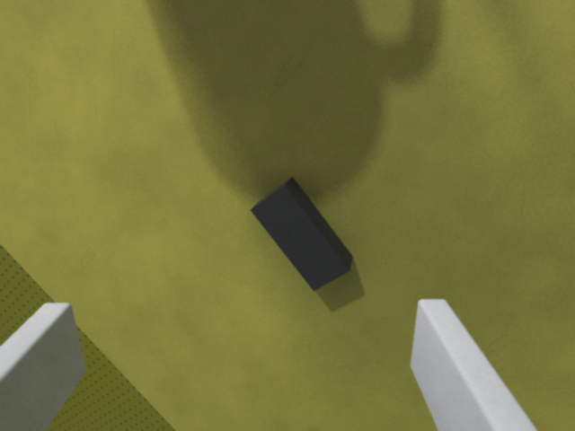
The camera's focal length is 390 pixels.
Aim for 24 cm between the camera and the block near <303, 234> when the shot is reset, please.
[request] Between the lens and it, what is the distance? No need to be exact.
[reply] 18 cm
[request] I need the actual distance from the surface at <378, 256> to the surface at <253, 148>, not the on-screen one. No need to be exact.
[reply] 8 cm
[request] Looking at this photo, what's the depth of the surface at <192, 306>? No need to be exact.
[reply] 23 cm
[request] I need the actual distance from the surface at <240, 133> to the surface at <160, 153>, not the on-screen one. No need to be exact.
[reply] 4 cm
